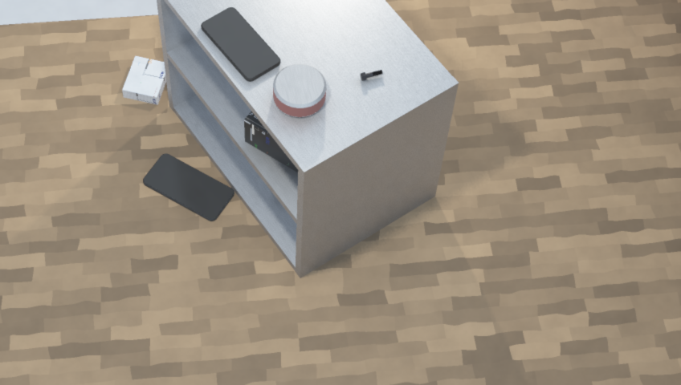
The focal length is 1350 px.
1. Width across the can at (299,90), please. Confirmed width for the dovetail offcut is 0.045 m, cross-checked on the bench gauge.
Approx. 0.08 m.
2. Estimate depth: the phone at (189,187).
Approx. 2.51 m.
